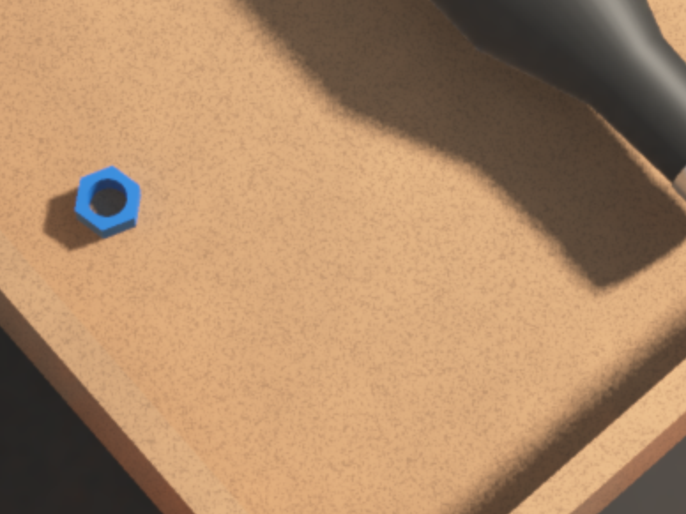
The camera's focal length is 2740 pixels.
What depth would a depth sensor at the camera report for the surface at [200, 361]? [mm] 874
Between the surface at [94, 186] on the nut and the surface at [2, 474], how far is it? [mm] 97
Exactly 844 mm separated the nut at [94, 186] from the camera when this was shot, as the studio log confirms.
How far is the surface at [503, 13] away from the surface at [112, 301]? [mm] 149
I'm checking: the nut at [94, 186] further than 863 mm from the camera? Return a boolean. False
